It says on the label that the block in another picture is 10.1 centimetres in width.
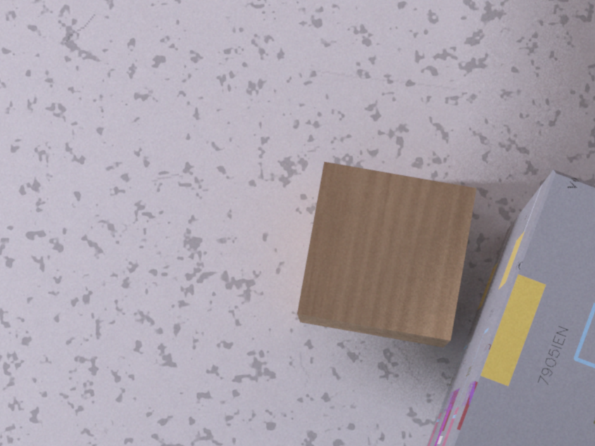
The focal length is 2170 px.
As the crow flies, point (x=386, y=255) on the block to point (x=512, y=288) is 11.2 centimetres.
